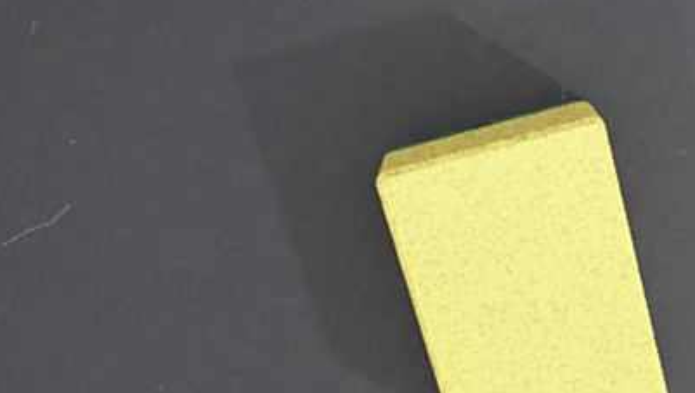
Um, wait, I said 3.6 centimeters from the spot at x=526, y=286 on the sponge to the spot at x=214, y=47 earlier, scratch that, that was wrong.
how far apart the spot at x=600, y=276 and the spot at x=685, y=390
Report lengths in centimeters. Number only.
8

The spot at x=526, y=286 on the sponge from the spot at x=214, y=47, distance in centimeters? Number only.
13.1

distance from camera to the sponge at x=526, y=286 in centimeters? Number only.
30.1

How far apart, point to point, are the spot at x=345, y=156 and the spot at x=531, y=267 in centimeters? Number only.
7.8

